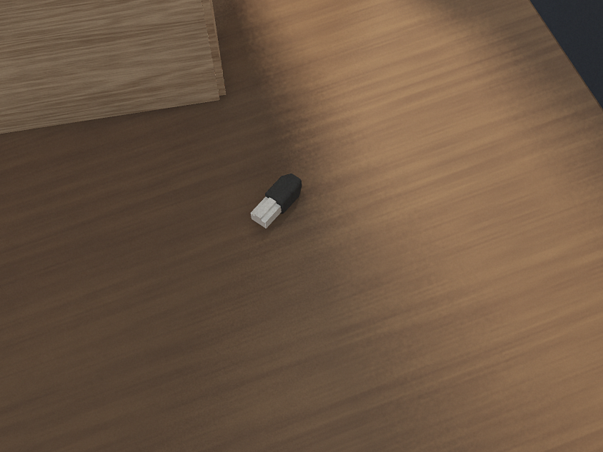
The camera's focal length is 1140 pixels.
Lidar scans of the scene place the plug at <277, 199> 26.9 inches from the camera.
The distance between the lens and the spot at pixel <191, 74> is 28.1 inches.
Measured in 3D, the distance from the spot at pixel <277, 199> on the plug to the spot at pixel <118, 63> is 5.1 inches.
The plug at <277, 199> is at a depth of 26.9 inches.
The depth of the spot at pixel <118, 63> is 27.4 inches.
